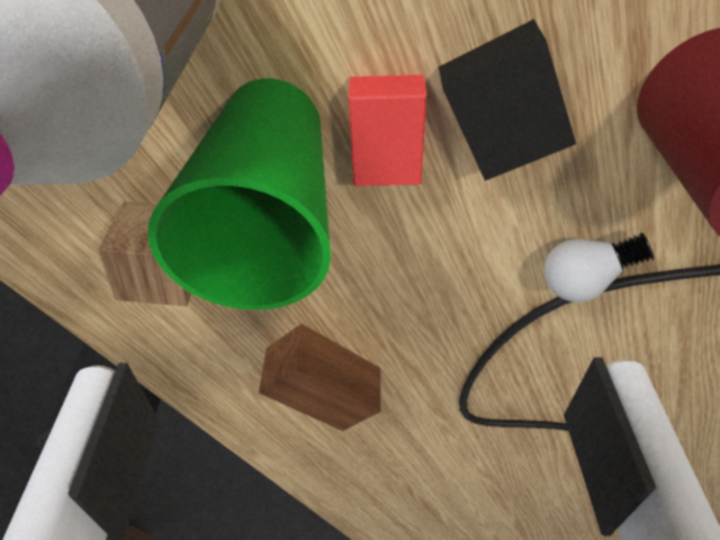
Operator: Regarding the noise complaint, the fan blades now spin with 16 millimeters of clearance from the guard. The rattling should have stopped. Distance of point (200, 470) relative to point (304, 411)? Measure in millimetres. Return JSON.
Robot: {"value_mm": 1836}
